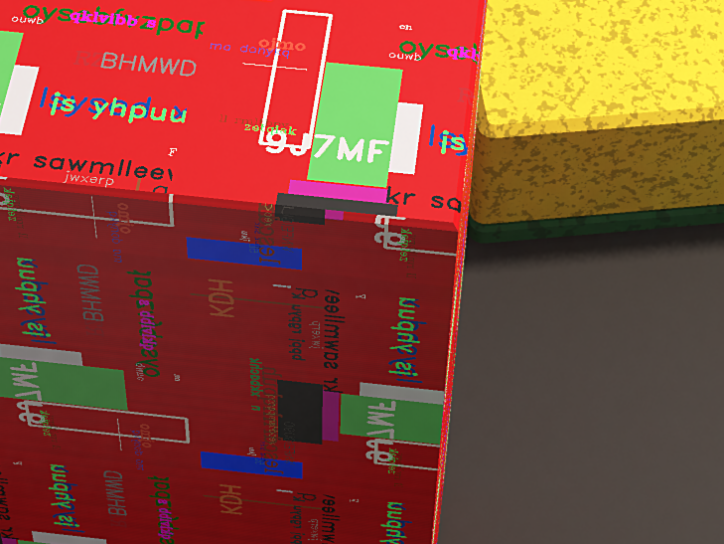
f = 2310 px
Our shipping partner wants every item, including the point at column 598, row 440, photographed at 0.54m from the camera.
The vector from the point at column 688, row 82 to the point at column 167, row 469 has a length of 0.187m.
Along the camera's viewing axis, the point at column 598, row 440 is 0.487m out.
